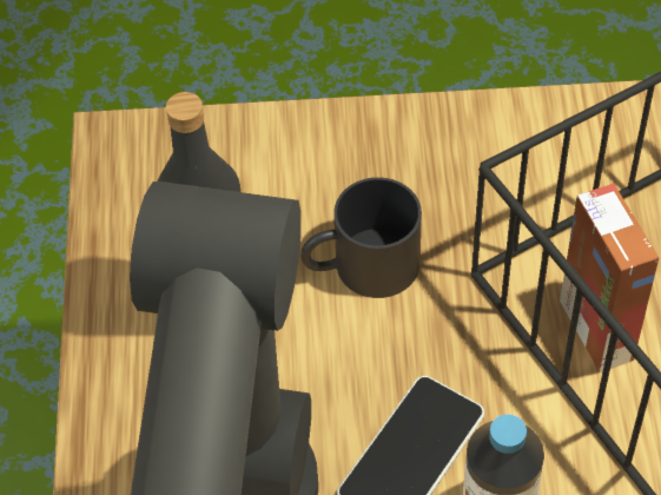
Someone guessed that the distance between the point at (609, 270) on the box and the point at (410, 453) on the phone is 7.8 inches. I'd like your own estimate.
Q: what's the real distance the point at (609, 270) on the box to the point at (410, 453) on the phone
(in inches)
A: 9.8
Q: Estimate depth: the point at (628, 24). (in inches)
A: 114.6
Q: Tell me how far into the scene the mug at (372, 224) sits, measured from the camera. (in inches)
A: 63.6
